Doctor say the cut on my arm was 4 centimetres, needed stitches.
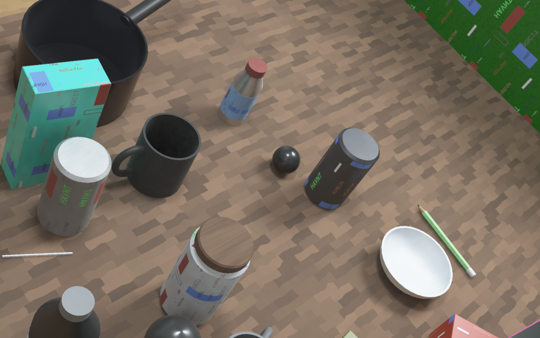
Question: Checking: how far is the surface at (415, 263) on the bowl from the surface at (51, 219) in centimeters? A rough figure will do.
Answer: 54 centimetres

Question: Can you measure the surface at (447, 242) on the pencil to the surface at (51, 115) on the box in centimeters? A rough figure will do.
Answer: 65 centimetres

